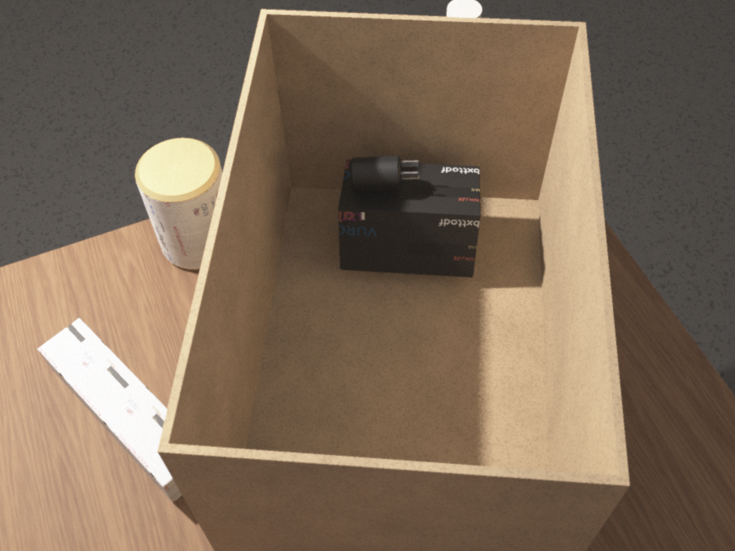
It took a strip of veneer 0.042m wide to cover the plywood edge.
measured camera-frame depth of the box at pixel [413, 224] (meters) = 0.739
